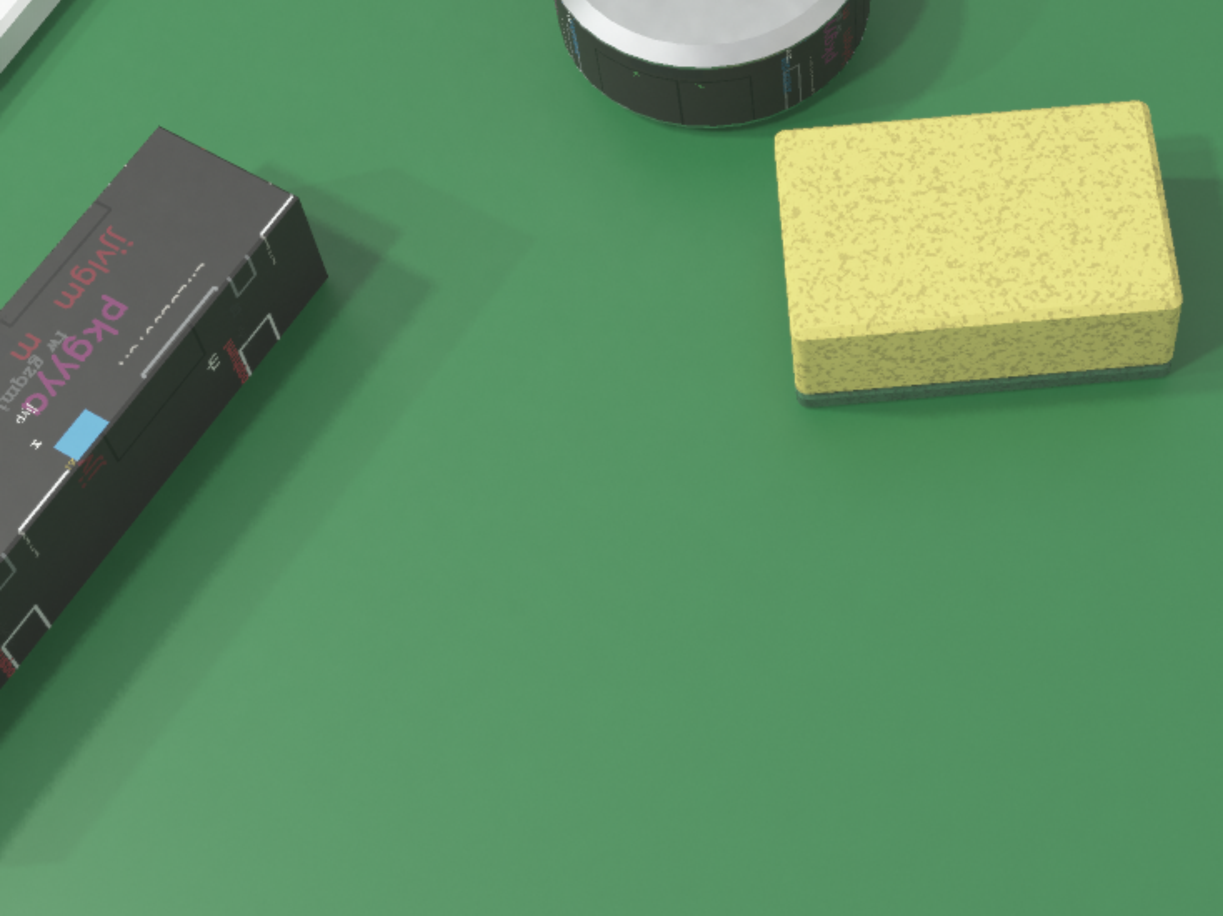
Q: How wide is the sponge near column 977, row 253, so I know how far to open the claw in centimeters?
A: Approx. 9.3 cm
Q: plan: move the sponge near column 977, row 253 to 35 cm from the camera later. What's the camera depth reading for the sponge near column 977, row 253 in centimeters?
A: Approx. 62.8 cm
